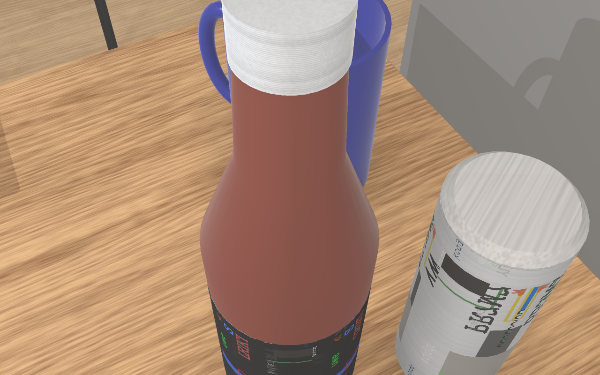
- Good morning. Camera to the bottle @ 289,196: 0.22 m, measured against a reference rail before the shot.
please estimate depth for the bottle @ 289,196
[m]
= 0.22
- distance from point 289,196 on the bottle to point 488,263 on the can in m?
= 0.113
